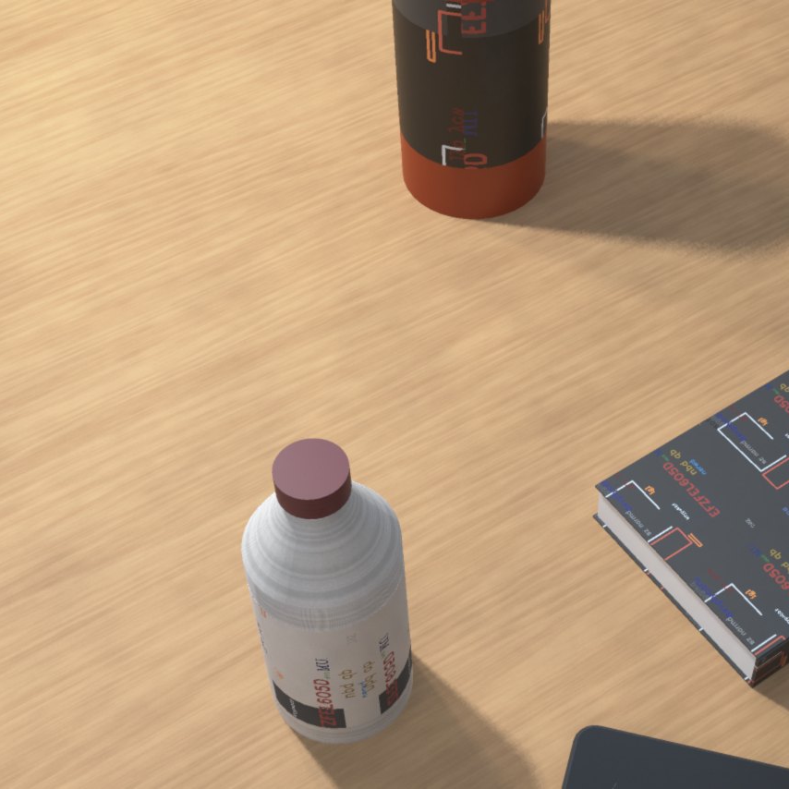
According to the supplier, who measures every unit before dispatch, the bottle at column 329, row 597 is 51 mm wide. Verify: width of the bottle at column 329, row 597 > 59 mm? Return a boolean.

False

